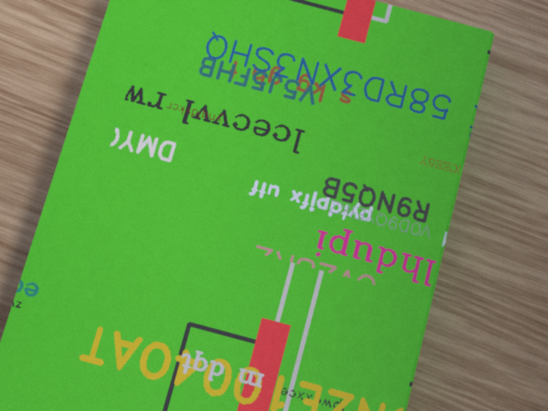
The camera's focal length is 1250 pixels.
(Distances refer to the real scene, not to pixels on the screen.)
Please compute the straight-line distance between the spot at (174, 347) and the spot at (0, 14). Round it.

13cm or so.

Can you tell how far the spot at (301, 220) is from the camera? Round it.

That's 39cm.

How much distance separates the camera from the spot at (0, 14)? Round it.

Around 42cm.

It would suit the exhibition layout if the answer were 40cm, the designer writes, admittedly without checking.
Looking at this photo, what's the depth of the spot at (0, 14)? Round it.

Looks like 42cm.

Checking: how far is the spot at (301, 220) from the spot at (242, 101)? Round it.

Around 4cm, point to point.

